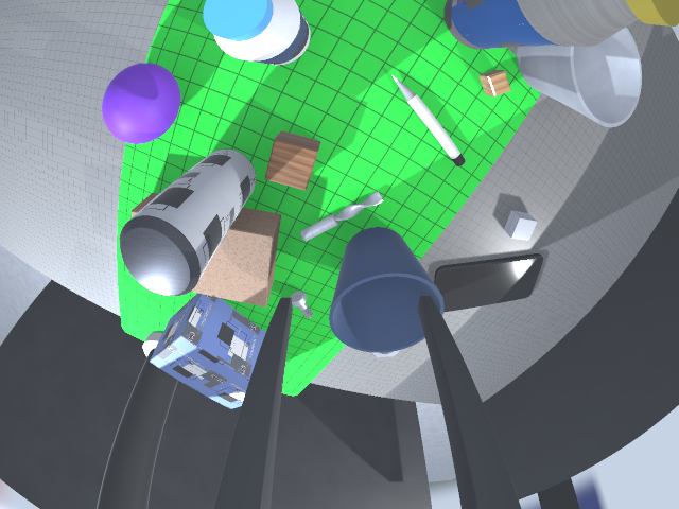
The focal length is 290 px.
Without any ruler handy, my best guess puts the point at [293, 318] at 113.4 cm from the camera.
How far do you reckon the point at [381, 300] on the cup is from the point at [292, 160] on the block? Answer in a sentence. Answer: The 3D distance between the point at [381, 300] on the cup and the point at [292, 160] on the block comes to 16.1 cm.
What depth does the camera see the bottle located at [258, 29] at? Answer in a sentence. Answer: In camera coordinates, the bottle located at [258, 29] has a depth of 9.7 cm.
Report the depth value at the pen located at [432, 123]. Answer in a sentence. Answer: The camera sees the pen located at [432, 123] at a depth of 20.7 cm.
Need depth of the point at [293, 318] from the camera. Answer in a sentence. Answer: In camera coordinates, the point at [293, 318] has a depth of 34.6 cm.
